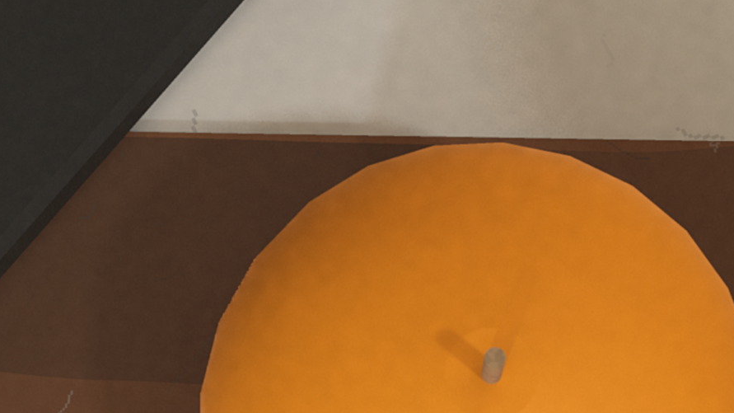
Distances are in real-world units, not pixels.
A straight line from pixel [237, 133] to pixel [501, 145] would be 3 in long.
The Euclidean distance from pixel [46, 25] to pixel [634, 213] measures 5 in.
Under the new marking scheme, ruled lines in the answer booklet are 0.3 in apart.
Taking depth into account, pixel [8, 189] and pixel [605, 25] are 4 in apart.
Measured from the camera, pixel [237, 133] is 11 in away.
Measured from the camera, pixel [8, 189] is 11 in away.
